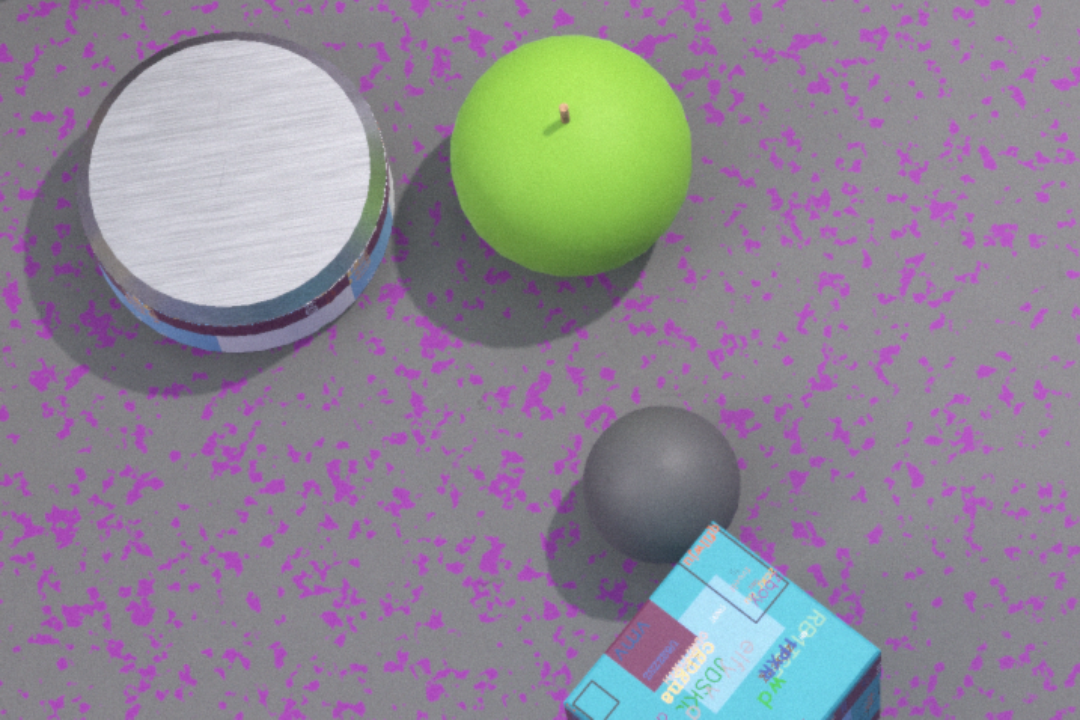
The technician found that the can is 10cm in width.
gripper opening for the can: 10cm
